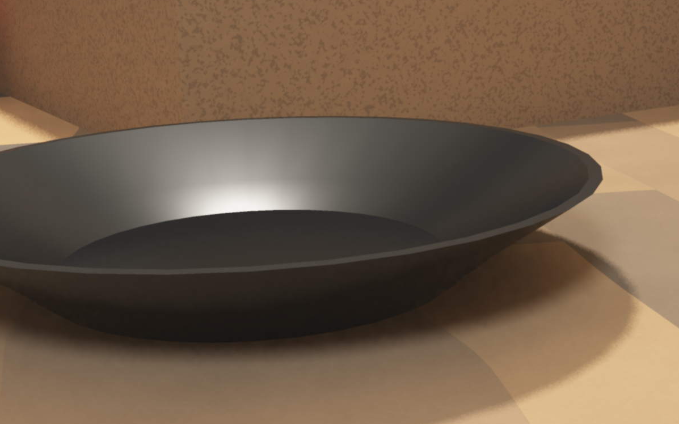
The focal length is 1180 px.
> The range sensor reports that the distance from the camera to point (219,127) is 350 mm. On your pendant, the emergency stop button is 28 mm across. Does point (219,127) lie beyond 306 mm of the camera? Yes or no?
yes
